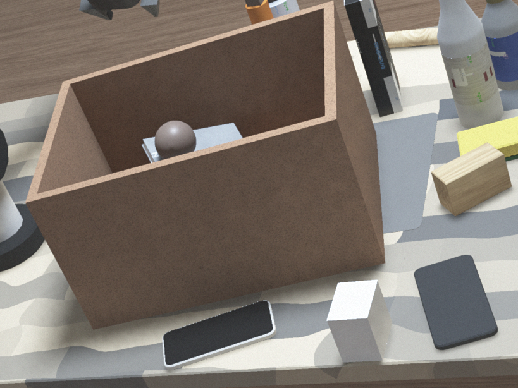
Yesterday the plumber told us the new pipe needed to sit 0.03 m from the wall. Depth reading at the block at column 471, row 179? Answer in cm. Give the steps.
Physical span ≈ 9.1 cm
Opposite edges: (438, 196), (505, 161)
Span in pixels = sqrt((505 - 438)^2 + (196 - 161)^2) = 76 px
Focal length ≈ 1240 px
Depth = focal length * physical span / span in pixels = 1240 * 9.1 / 76 = 148.5 cm
